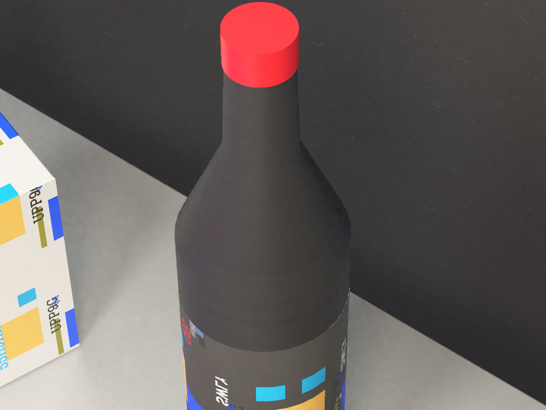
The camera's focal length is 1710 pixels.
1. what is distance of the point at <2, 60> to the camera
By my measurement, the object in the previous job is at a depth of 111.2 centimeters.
131.9 centimeters.
